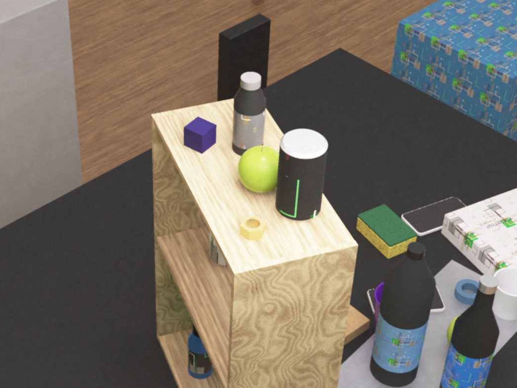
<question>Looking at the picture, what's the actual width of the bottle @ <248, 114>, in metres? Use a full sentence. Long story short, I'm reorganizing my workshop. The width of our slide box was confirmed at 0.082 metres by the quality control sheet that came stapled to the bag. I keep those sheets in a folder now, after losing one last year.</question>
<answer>The span of the bottle @ <248, 114> from edge to edge is 0.05 metres.</answer>
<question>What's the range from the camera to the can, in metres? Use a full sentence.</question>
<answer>In camera coordinates, the can has a depth of 1.45 metres.</answer>
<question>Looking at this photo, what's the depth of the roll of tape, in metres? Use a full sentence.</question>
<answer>The range from the camera to the roll of tape is 2.11 metres.</answer>
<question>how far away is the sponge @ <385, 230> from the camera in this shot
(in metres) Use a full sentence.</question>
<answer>The range from the camera to the sponge @ <385, 230> is 2.23 metres.</answer>
